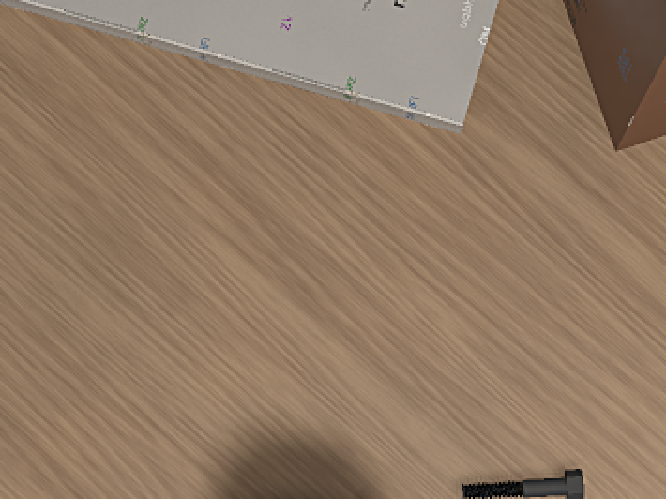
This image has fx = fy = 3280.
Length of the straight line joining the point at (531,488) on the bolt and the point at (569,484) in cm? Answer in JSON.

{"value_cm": 1.2}

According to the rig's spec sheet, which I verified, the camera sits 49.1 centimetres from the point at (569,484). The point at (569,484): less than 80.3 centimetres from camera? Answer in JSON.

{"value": true}

